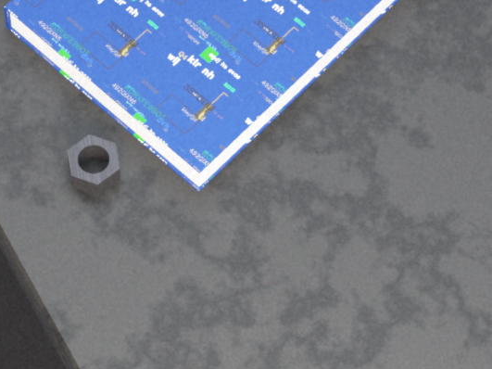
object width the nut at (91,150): 25 mm
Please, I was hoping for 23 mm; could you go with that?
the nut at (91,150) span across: 25 mm
